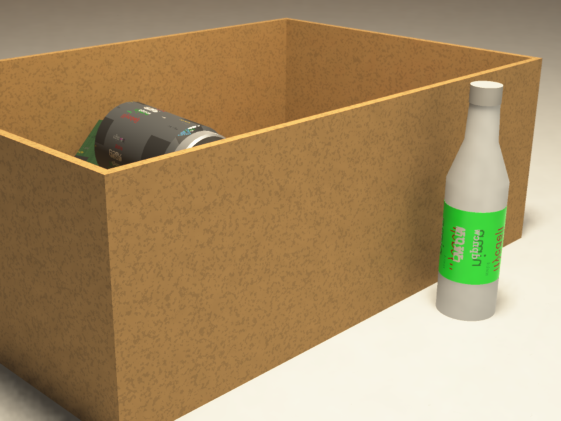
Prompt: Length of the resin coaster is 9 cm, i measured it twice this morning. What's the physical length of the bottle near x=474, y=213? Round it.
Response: 23 cm

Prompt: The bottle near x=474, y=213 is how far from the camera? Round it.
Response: 84 cm

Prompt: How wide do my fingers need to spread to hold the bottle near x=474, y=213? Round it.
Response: 6 cm

